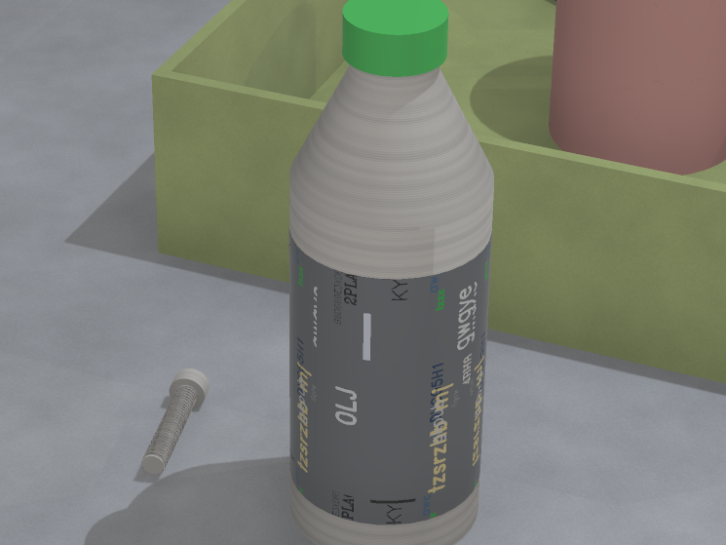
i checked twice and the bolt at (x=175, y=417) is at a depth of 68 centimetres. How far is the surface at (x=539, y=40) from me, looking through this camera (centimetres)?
91

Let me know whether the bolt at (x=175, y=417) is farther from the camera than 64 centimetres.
yes

